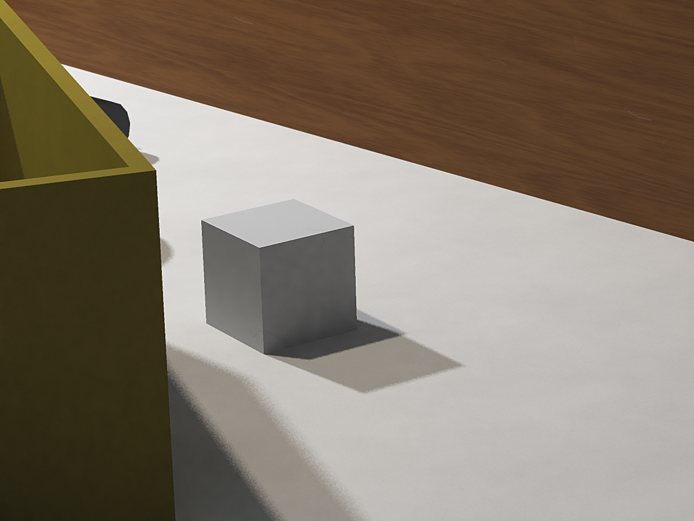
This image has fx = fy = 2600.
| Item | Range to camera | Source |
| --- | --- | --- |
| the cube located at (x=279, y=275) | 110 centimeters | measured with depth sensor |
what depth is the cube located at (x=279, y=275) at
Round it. 110 centimeters
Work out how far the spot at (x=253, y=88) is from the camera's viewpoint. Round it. 145 centimeters
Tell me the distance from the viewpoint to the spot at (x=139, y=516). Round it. 93 centimeters
